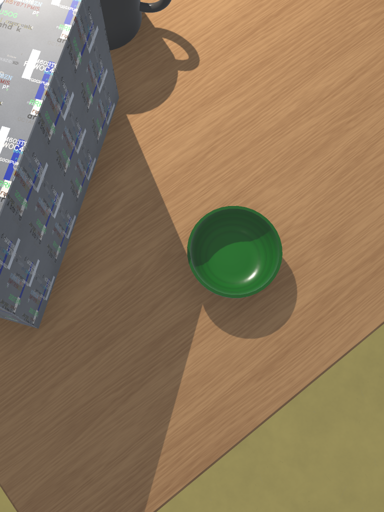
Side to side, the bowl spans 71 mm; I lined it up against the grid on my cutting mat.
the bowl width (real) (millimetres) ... 71
